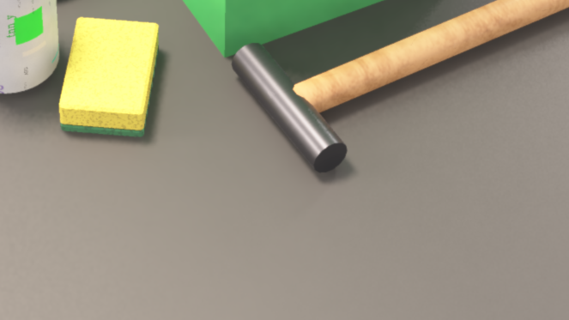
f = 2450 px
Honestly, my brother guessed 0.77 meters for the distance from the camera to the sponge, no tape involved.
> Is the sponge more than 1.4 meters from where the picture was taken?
yes
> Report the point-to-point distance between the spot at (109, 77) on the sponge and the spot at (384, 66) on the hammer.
0.19 meters
